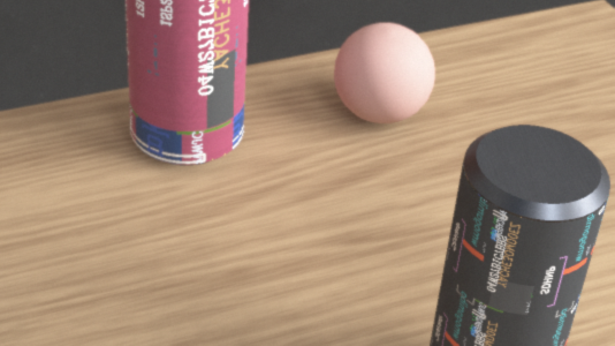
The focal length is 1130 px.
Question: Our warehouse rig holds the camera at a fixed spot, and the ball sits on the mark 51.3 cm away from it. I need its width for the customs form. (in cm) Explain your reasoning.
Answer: Depth ≈ 51.3 cm (given)
Opposite edges: (334, 73), (434, 73)
Size in pixels = 434 - 334 = 100 px
Physical size = depth · size in pixels / focal length = 51.3 · 100 / 1130 = 4.5 cm
